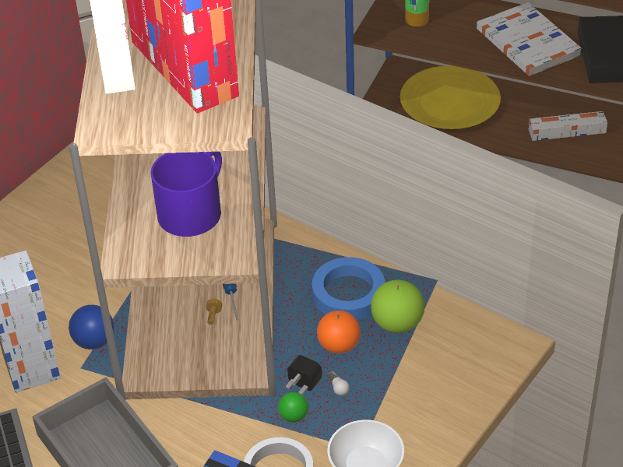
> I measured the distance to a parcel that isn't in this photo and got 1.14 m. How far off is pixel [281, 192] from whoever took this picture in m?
2.65 m
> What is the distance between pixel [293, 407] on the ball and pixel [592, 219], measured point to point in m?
0.54 m
